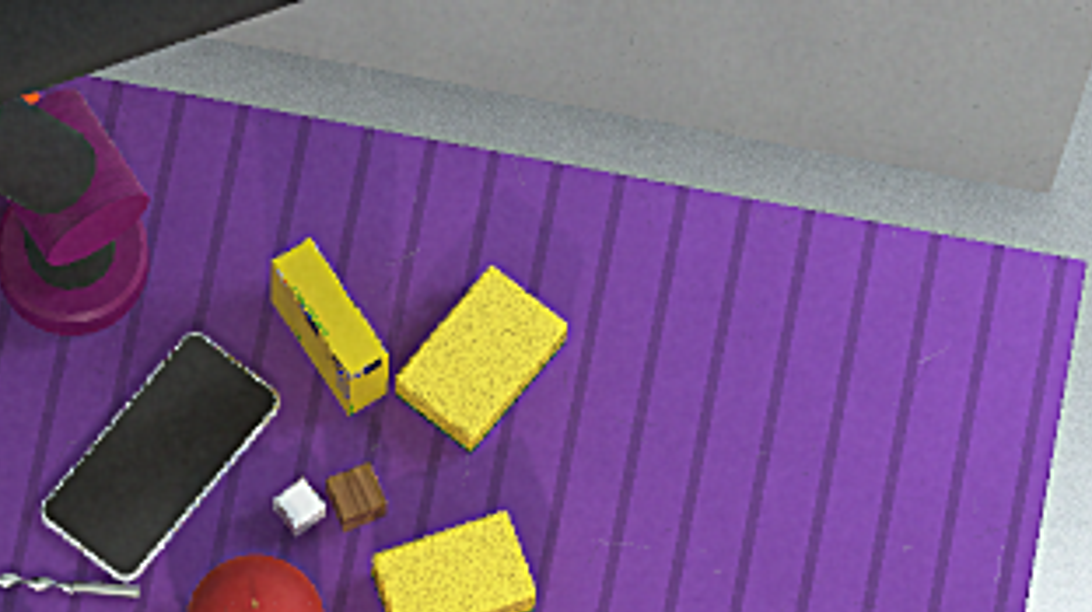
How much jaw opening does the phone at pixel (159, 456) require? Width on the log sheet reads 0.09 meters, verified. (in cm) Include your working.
True span = 9.0 cm (from the question)
Answer: 9.0 cm
